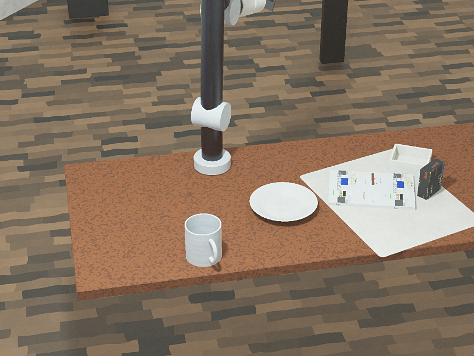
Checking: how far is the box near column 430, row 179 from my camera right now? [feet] Approx. 8.8ft.
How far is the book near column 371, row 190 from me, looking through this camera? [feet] Approx. 8.9ft.
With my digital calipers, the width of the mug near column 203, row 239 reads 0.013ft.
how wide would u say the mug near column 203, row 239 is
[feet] It looks closer to 0.3ft, so I'd double-check that 0.013ft.
